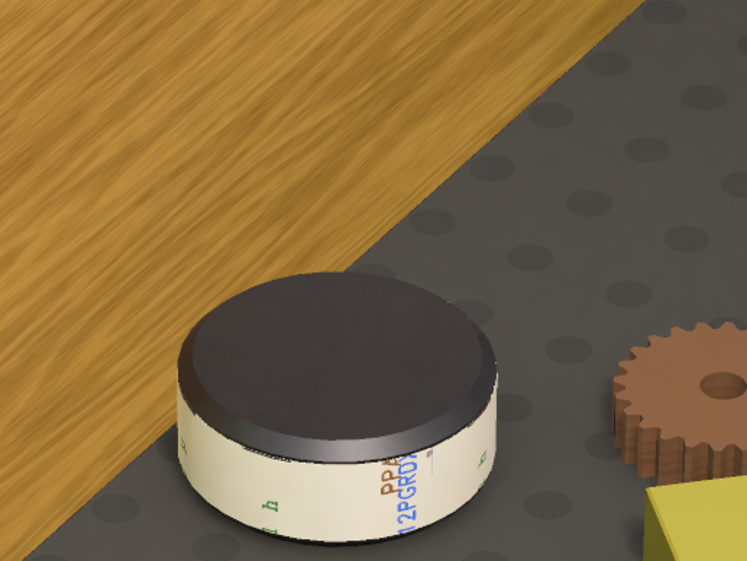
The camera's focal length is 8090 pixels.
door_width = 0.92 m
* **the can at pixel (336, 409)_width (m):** 0.08
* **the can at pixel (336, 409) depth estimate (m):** 2.13
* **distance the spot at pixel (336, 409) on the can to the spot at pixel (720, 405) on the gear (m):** 0.11
